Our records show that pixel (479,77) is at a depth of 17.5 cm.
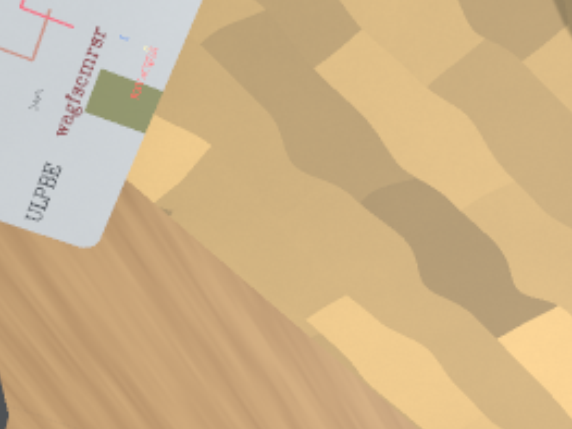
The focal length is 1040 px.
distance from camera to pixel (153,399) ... 21.8 cm.
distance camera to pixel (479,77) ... 17.5 cm.
